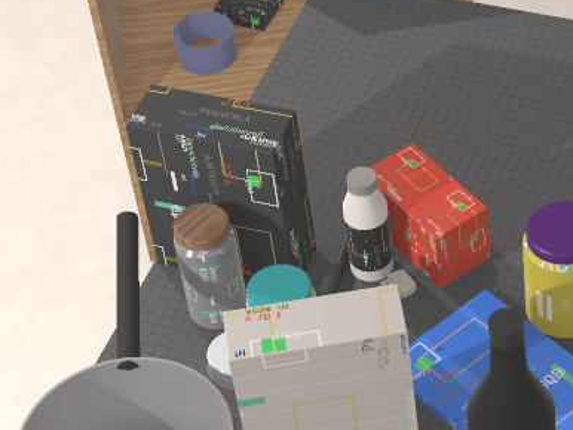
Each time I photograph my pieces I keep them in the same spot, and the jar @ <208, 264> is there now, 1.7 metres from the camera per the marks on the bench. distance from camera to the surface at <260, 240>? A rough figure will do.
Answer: The depth is 1.8 metres.
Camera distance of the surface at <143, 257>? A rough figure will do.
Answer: It's 2.7 metres away.
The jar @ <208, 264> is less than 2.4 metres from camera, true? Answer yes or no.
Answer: Yes
